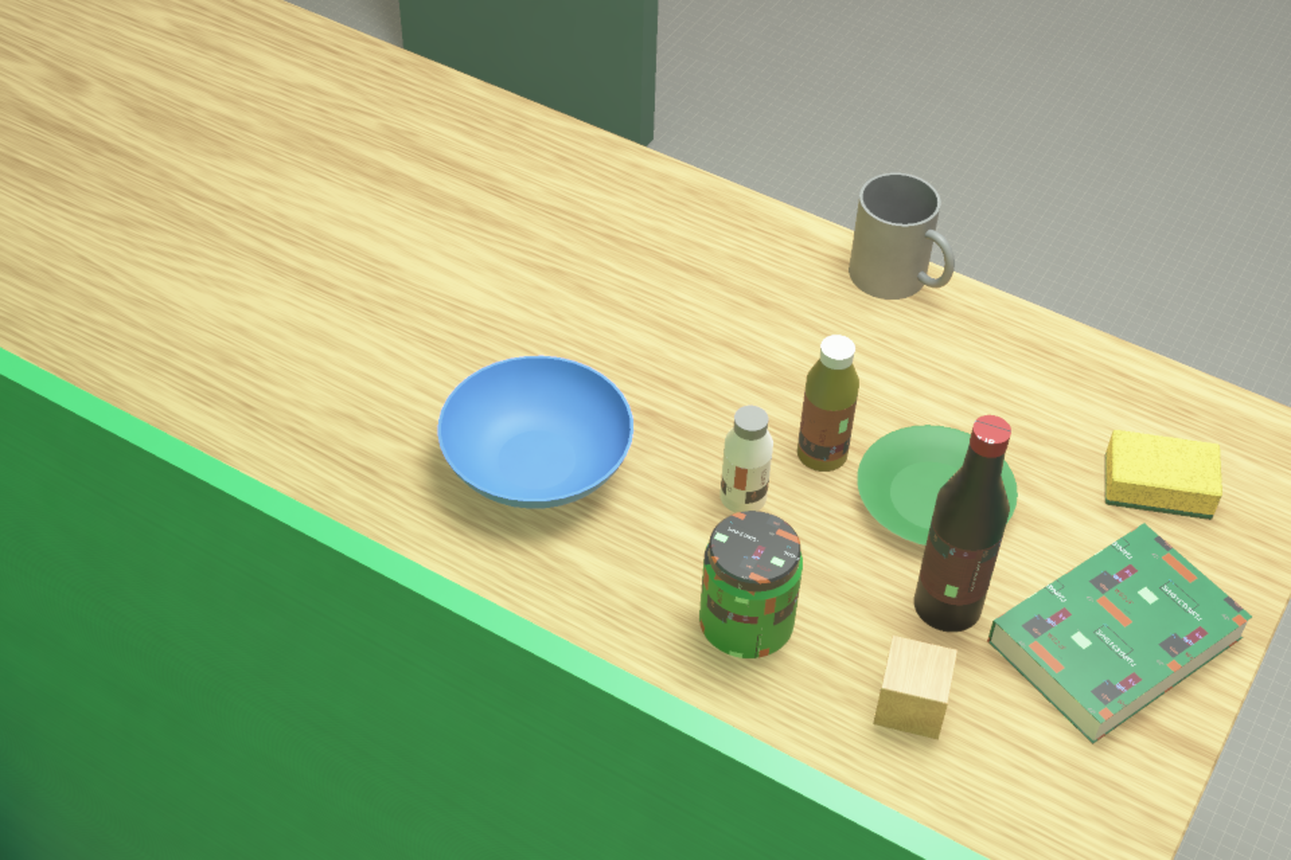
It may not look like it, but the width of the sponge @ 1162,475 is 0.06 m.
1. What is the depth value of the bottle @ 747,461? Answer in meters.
1.35 m
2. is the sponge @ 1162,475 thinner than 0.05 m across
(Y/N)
N
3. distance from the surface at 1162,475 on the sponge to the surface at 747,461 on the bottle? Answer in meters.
0.33 m
